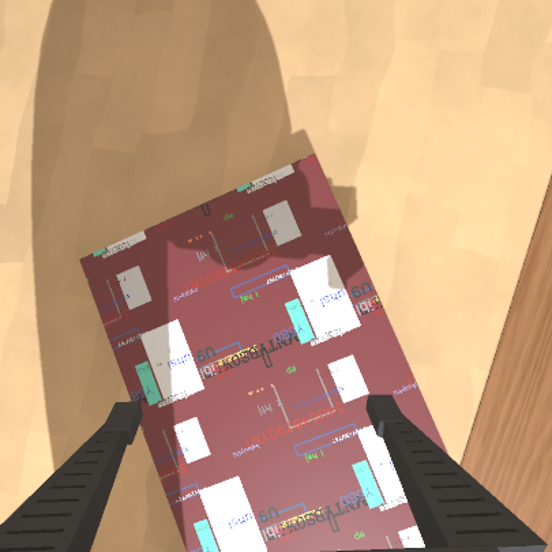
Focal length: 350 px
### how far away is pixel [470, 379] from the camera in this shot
21.2 cm

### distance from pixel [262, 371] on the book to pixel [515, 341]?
15.5 cm

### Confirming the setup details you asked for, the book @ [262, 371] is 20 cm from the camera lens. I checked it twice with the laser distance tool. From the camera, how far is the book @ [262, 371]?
20 cm

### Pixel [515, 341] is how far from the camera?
22.1 cm

